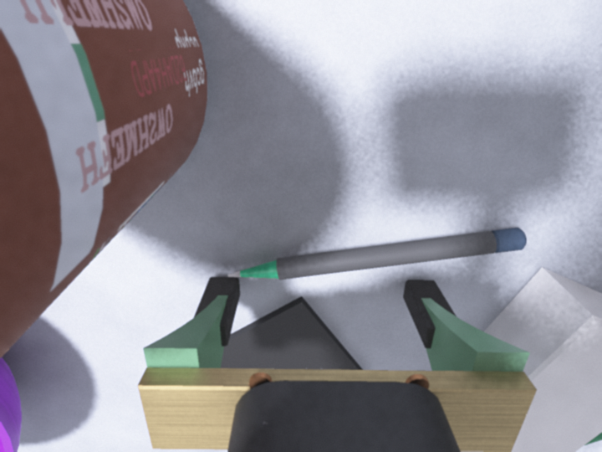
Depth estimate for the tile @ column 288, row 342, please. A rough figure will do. Approximately 14 cm
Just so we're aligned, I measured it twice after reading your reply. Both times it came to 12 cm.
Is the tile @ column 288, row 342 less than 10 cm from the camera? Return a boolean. False
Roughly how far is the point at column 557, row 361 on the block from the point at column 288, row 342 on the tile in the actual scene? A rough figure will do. Approximately 8 cm
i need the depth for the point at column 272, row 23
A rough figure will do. Approximately 8 cm
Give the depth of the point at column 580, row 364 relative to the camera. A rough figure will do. Approximately 10 cm
